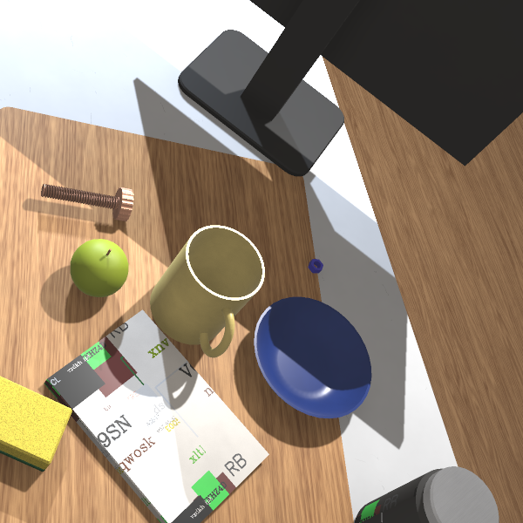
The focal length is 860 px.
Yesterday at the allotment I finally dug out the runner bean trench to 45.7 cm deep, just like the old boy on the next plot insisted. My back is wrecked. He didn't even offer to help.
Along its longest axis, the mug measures 13.8 cm.
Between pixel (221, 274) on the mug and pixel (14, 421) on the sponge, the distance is 29.9 cm.
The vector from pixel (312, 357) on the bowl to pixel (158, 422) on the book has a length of 22.4 cm.
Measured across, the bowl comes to 15.1 cm.
